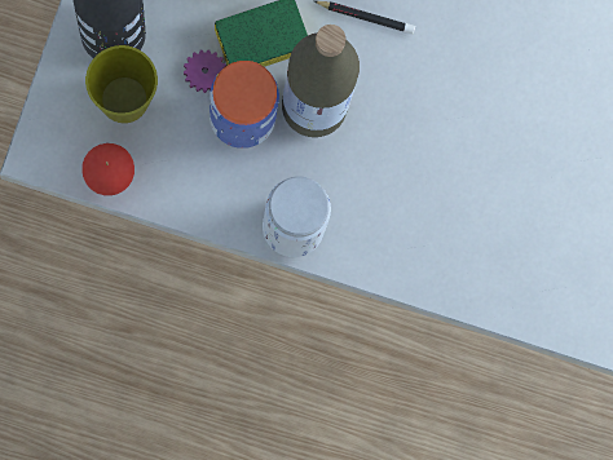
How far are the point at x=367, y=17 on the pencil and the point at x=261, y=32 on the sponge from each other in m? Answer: roughly 0.13 m
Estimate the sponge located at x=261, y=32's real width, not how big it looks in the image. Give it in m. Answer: roughly 0.07 m
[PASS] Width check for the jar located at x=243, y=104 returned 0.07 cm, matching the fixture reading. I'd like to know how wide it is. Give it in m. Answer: That 0.07 cm doesn't fit this picture. I'd estimate 0.07 m.
